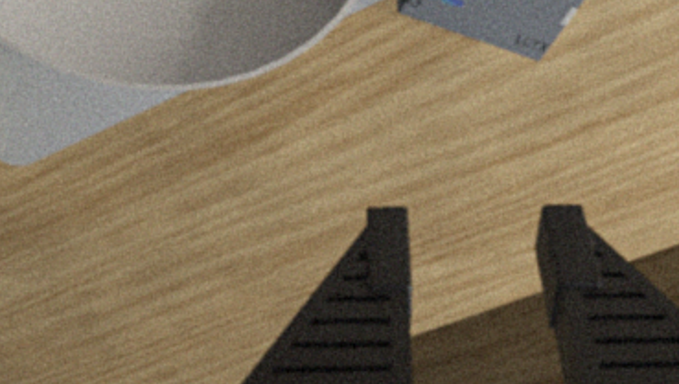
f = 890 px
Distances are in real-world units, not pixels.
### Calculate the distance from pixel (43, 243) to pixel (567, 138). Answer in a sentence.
Taking depth into account, pixel (43, 243) and pixel (567, 138) are 30.4 centimeters apart.

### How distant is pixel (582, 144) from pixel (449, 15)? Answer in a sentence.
Taking depth into account, pixel (449, 15) and pixel (582, 144) are 14 centimeters apart.

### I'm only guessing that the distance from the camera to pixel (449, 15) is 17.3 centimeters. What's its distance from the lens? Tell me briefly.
Pixel (449, 15) sits 37 centimeters from the camera.

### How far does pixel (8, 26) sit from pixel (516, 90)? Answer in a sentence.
The direct distance between pixel (516, 90) and pixel (8, 26) works out to 23.9 centimeters.

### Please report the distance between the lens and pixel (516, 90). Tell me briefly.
The range from the camera to pixel (516, 90) is 44.2 centimeters.

